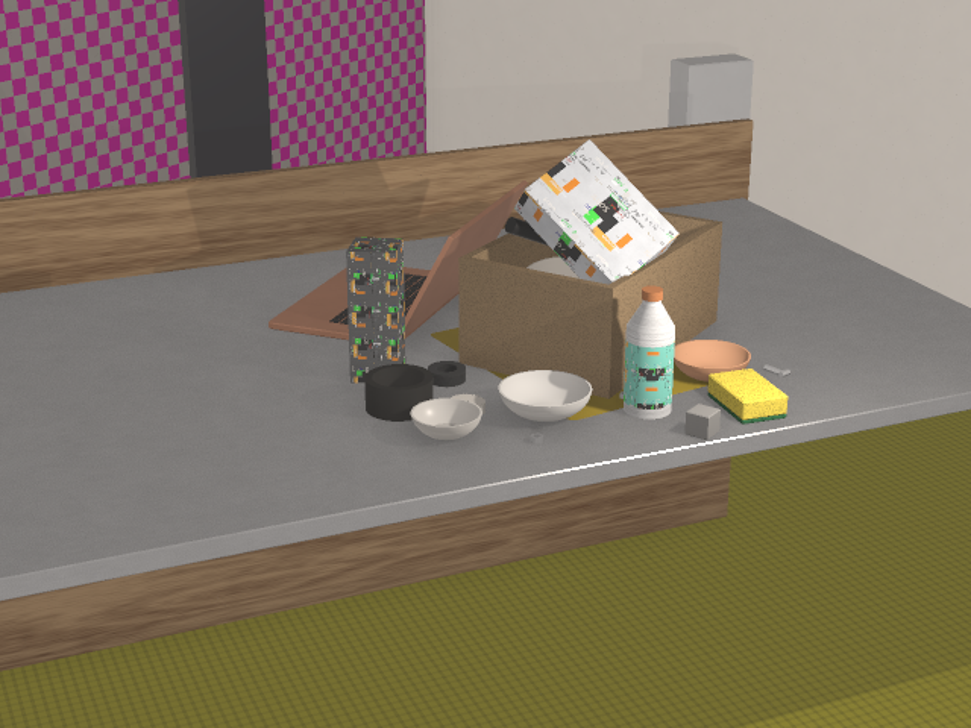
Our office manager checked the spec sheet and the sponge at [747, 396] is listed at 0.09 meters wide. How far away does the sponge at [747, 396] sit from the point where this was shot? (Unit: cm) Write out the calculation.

Physical span = 9.0 cm (given)
Edges: (714, 400), (782, 391)
Span in the image = √((782 − 714)² + (400 − 391)²) = 69 px
Focal length ≈ 1600 px
Depth = focal length × physical span / span in the image = 1600 × 9.0 / 69 = 208.7 cm
